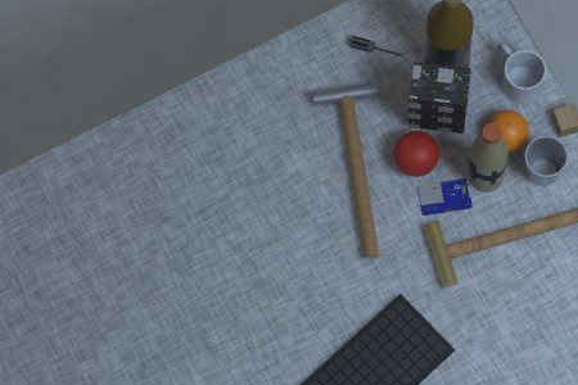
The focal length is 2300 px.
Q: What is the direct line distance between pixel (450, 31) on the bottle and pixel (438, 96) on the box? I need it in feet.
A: 0.4
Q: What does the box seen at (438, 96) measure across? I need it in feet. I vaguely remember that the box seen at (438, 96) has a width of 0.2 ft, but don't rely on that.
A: 0.3
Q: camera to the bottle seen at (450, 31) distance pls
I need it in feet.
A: 12.2
